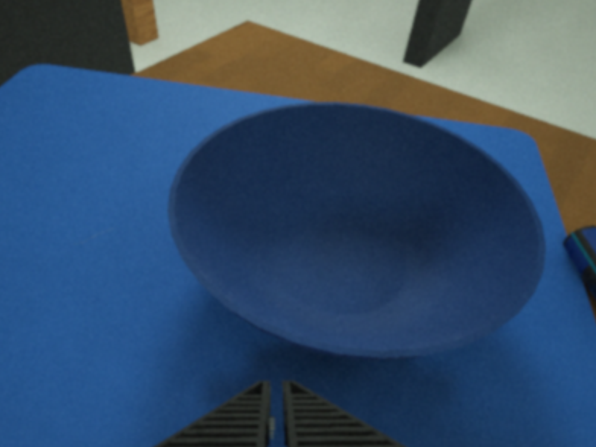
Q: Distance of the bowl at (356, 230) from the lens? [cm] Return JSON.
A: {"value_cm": 26.6}
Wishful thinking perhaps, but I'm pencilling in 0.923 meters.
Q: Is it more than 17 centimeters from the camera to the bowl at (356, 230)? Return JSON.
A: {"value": true}
